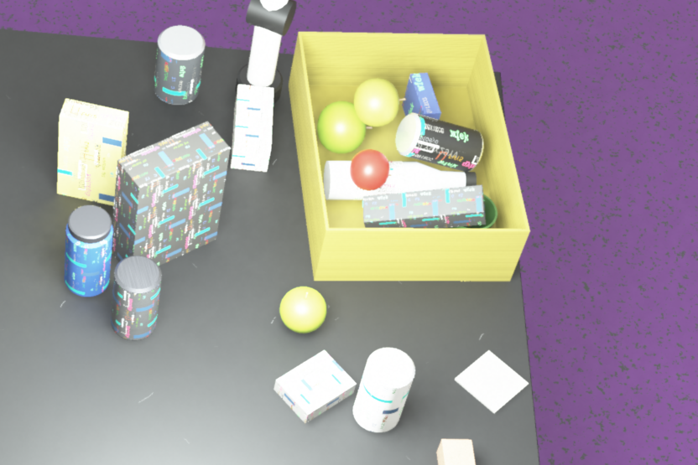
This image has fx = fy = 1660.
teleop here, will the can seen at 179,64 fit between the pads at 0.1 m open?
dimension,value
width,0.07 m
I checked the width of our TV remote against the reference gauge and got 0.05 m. Yes.
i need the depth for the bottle About 2.5 m.
